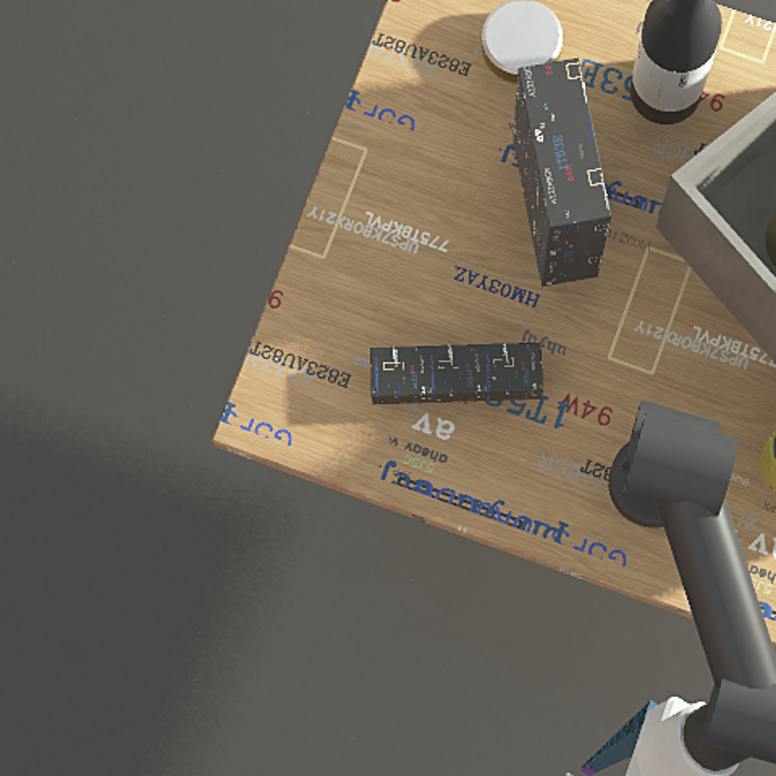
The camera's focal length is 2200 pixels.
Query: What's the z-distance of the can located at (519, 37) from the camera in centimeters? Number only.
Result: 230
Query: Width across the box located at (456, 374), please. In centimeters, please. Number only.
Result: 6
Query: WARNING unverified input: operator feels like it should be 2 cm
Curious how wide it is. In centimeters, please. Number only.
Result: 6
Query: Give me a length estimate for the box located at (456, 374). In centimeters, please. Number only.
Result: 17
